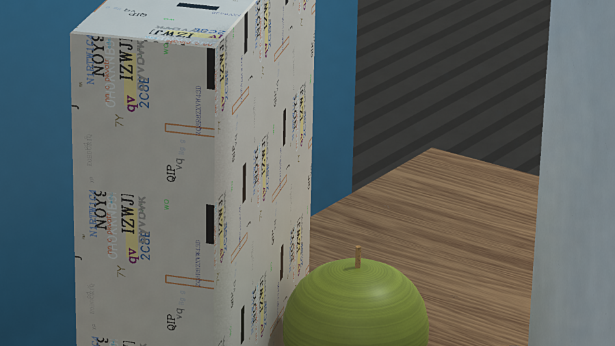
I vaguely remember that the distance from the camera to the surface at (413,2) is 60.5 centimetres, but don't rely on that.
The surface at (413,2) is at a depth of 366.9 centimetres.
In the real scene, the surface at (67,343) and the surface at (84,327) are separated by 23.8 centimetres, point to point.
